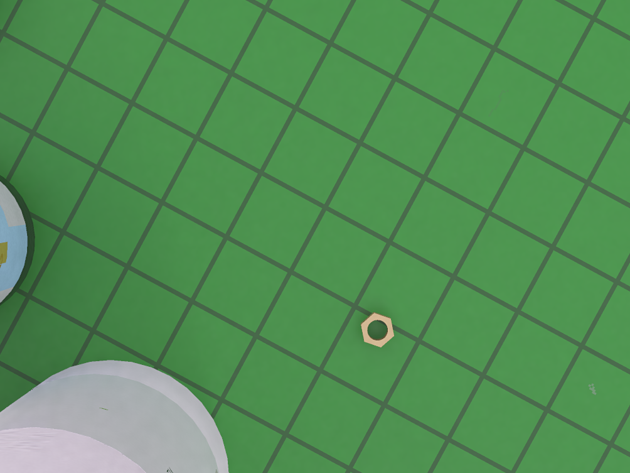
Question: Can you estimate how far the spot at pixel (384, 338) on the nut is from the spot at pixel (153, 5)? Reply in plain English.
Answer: Between the spot at pixel (384, 338) on the nut and the spot at pixel (153, 5), the distance is 0.129m.

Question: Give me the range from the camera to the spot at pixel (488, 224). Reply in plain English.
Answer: The distance between the lens and the spot at pixel (488, 224) is 0.539m.

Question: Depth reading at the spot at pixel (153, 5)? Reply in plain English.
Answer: The camera is separated from the spot at pixel (153, 5) by 0.537m.

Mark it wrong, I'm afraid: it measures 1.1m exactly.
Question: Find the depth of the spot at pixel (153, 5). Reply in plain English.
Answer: The spot at pixel (153, 5) is at a depth of 1.1m.

